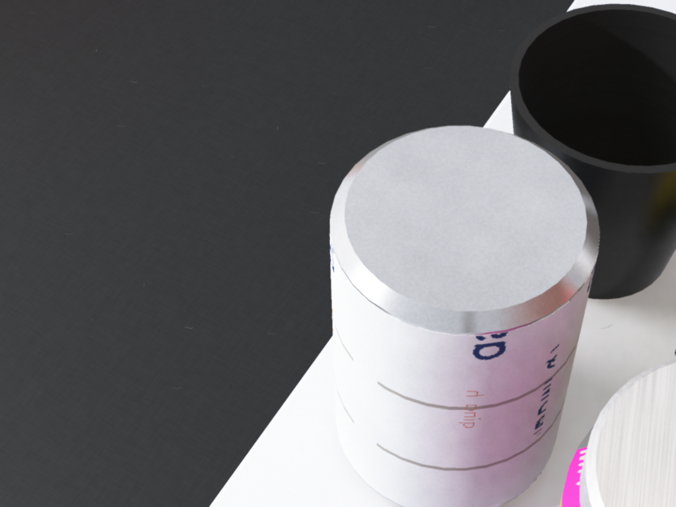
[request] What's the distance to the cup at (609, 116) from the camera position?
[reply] 482 mm
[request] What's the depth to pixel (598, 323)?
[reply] 469 mm
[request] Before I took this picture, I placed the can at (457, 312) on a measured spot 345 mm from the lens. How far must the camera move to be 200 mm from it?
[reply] 145 mm
